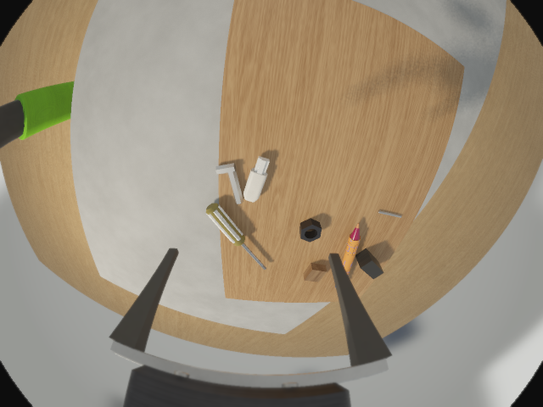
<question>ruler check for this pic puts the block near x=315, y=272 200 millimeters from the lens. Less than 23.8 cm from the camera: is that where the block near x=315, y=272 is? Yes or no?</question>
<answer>Yes.</answer>
